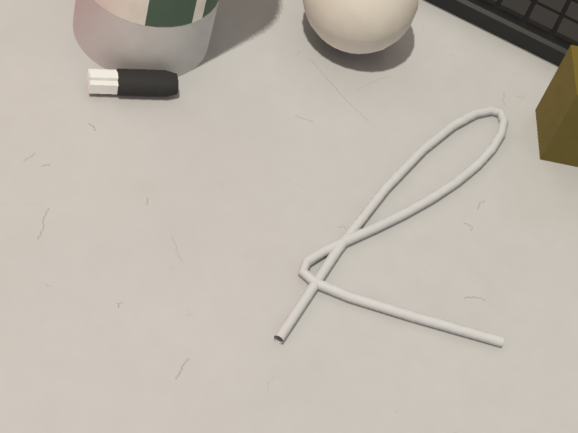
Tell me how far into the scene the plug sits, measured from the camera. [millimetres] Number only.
662
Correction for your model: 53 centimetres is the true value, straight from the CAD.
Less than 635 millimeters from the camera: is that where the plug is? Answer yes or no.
Yes.
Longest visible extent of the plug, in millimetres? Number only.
38
